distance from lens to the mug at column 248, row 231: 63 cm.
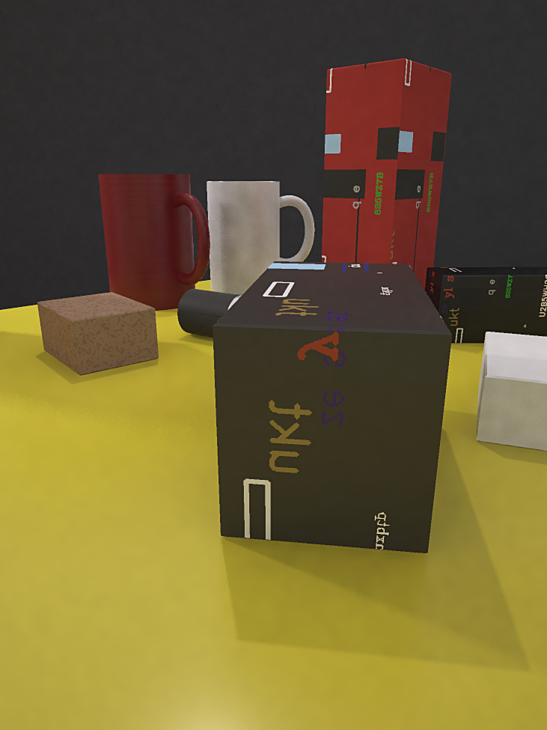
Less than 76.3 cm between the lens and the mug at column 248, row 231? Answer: yes
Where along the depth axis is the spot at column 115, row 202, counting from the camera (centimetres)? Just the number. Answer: 54.3
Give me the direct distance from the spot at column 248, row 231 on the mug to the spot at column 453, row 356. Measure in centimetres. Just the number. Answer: 30.1
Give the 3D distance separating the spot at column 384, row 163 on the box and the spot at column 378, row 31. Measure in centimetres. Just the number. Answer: 359.7
